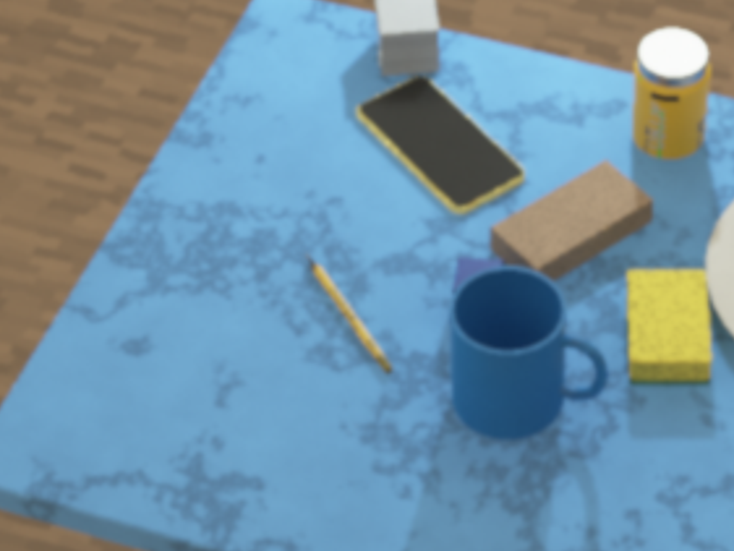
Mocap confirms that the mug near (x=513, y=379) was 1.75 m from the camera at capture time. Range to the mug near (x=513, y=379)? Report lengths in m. Seen from the camera, the mug near (x=513, y=379) lies at a depth of 1.75 m.
